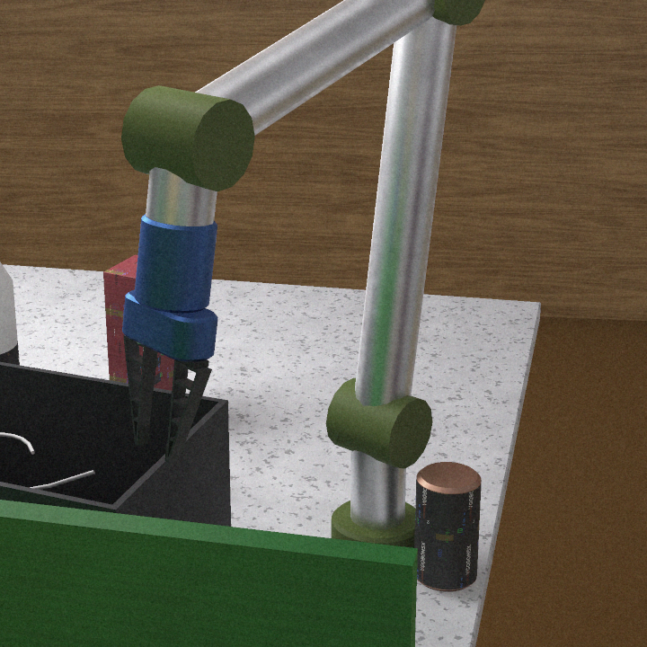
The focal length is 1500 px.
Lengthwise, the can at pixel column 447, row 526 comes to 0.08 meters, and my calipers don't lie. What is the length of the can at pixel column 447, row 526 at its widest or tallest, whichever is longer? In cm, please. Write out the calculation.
Physical size ~ 8.0 cm (your figure)
No estimate is needed, so the answer is 8.0 cm.
